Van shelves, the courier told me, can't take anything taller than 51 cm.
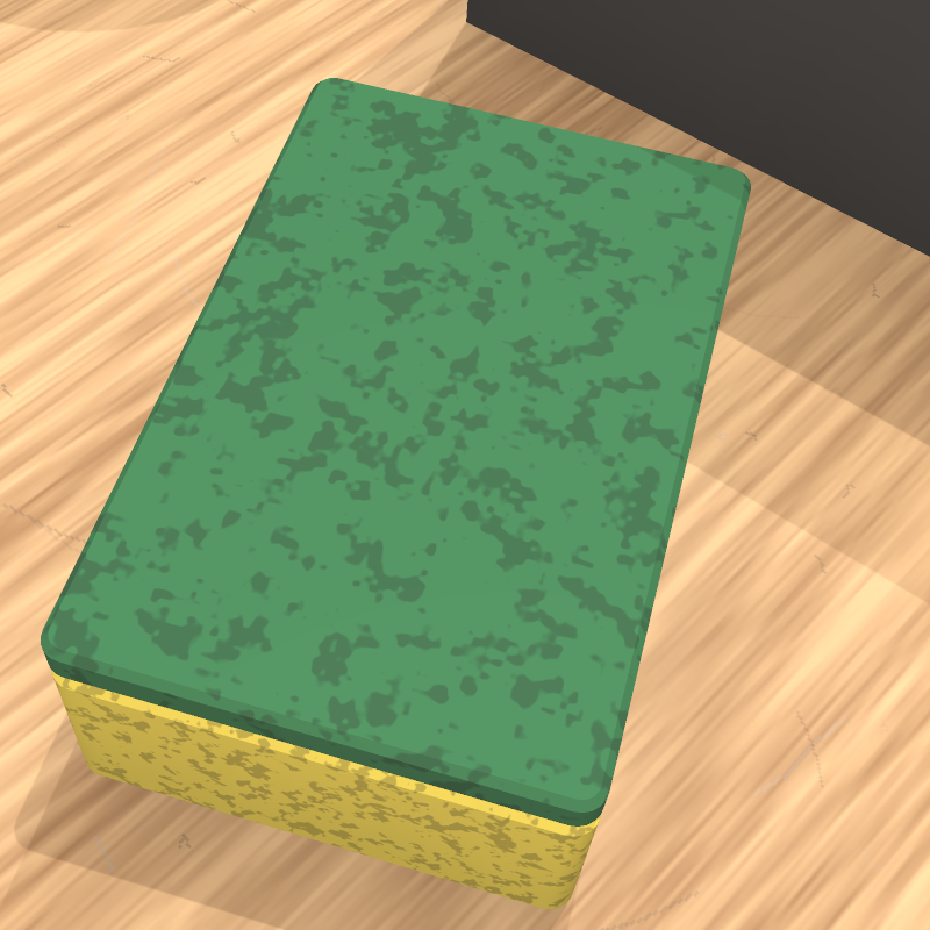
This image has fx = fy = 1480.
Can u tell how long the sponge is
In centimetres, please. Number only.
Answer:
10.4
